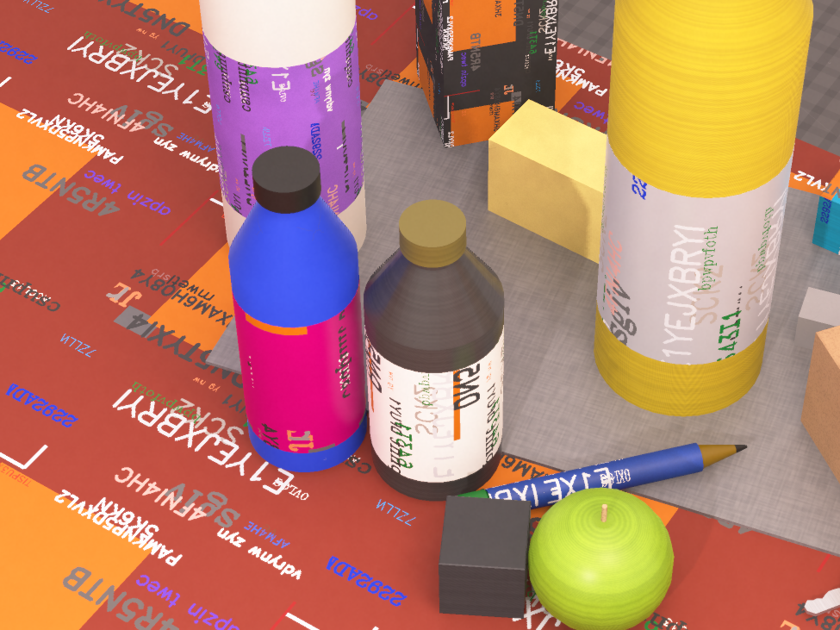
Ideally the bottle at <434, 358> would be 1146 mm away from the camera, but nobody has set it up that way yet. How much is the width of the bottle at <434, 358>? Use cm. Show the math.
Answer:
Distance from the camera ≈ 99.8 cm
Edge pixels: (366, 350), (503, 350)
Size in pixels = 503 − 366 = 137 px
Focal length ≈ 2160 px
Actual size = distance from the camera × size in pixels ÷ focal length = 99.8 × 137 ÷ 2160 = 6.3 cm
